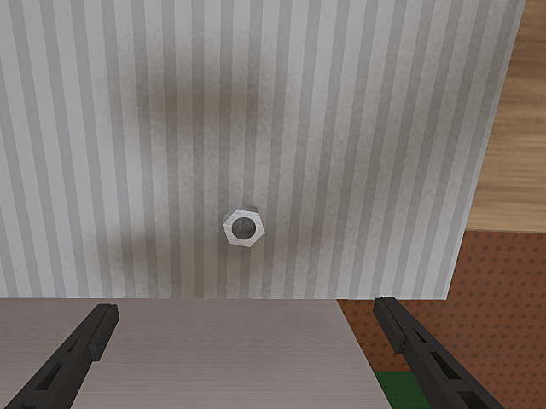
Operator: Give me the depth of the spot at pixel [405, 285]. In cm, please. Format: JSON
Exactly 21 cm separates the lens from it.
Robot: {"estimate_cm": 21}
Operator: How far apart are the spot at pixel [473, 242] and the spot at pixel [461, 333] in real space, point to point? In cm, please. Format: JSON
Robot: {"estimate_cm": 38.7}
